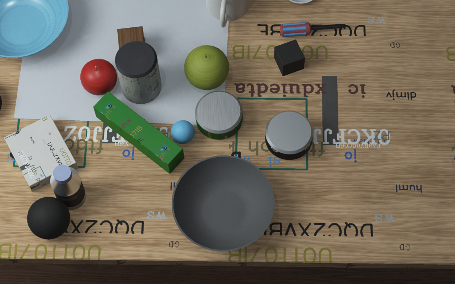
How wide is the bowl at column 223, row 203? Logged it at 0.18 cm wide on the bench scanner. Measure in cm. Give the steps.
0.18 cm can't be right, so I'll go by the picture.
Distance: about 187.0 cm
Opposite edges: (171, 203), (274, 203)
Size in pixels = 274 - 171 = 103 px
Focal length: about 1090 px
True size = distance * size in pixels / focal length = 187.0 * 103 / 1090 = 17.7 cm
